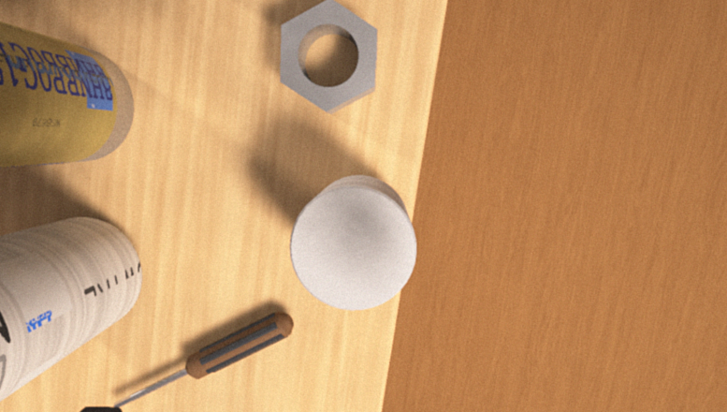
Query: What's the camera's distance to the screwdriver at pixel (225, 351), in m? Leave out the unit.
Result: 0.23
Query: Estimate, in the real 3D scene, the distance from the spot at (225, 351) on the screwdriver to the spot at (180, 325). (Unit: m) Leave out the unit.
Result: 0.03
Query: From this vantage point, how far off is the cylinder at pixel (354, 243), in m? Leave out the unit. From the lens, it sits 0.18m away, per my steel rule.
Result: 0.18
